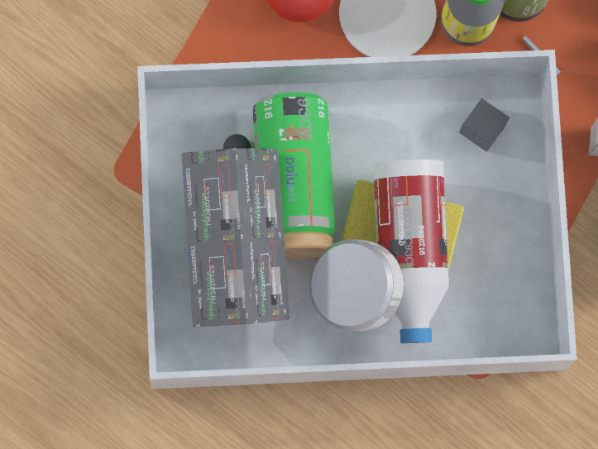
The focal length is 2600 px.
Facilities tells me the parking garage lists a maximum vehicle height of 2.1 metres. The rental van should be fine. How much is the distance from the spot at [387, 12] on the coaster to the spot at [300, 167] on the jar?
It comes to 0.21 metres.

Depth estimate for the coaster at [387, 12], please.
About 2.57 metres from the camera.

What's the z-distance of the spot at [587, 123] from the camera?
The spot at [587, 123] sits about 2.56 metres away.

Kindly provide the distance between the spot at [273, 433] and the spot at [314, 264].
The distance is about 0.18 metres.

